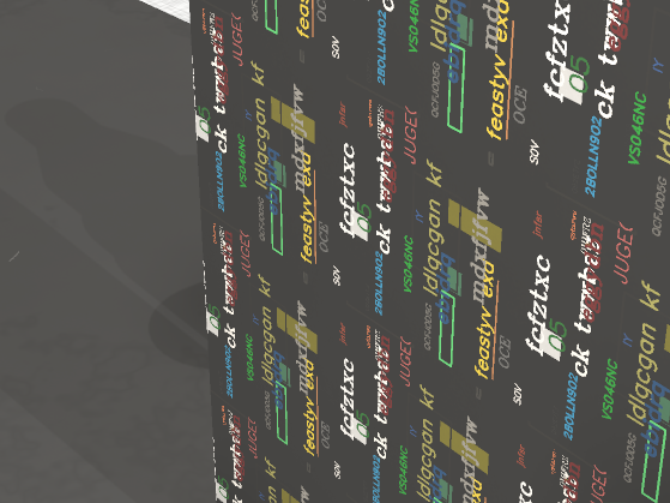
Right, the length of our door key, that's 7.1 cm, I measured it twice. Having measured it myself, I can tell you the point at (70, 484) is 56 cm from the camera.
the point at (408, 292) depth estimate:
39.7 cm.
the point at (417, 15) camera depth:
35.7 cm.
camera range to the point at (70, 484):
56 cm.
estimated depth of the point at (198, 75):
43.4 cm.
